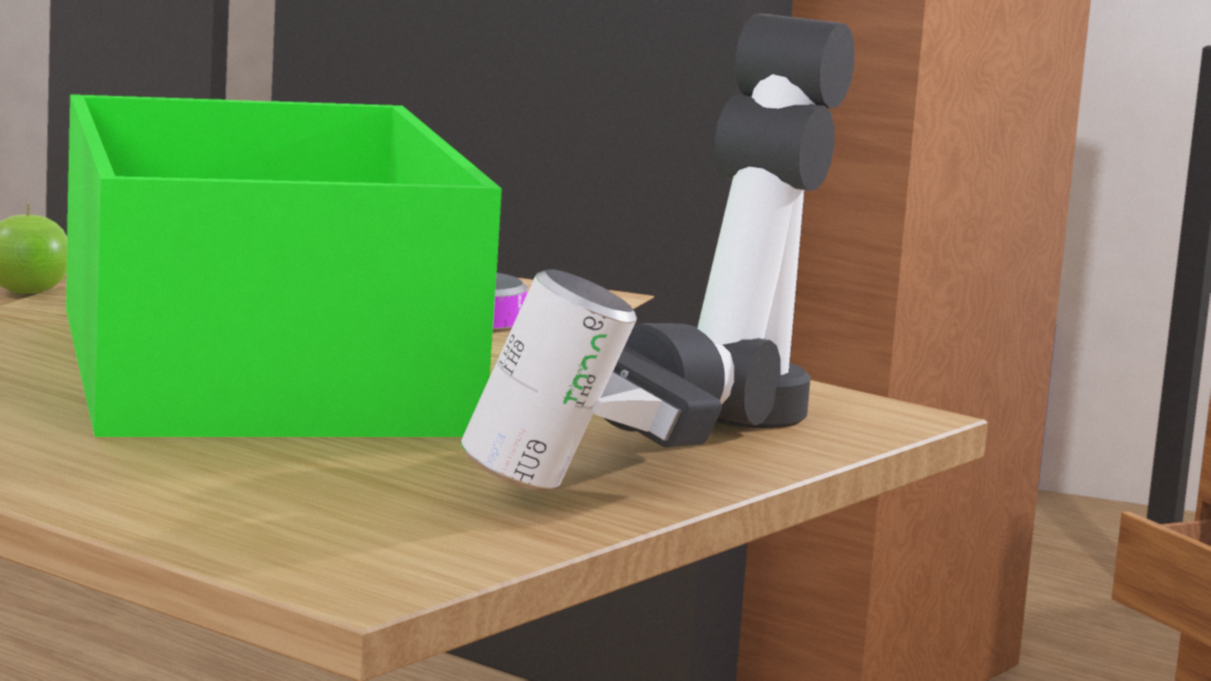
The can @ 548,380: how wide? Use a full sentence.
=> The width of the can @ 548,380 is 6 centimetres.
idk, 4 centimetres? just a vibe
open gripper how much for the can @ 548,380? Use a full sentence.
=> The can @ 548,380 measures 6 centimetres across.
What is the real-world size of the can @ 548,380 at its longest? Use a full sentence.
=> The true length of the can @ 548,380, not its pixel size, is 13 centimetres.
